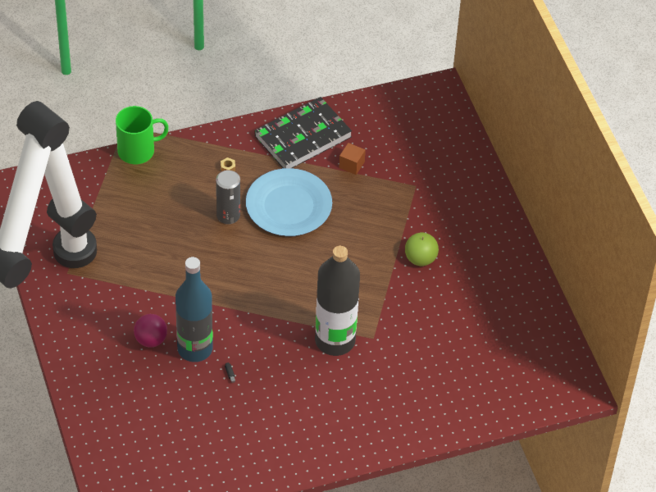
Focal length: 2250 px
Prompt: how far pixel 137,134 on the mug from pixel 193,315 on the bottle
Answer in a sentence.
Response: From pixel 137,134 on the mug to pixel 193,315 on the bottle it is 0.57 metres.

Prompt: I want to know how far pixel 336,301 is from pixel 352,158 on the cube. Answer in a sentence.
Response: Between pixel 352,158 on the cube and pixel 336,301, the distance is 0.54 metres.

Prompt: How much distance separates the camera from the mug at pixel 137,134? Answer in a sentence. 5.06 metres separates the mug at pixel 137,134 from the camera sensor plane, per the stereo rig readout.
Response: In camera coordinates, the mug at pixel 137,134 has a depth of 5.06 metres.

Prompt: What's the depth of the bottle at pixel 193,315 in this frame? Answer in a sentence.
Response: The bottle at pixel 193,315 sits 4.68 metres from the camera.

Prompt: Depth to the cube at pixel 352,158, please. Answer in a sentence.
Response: Along the camera's viewing axis, the cube at pixel 352,158 is 5.11 metres out.

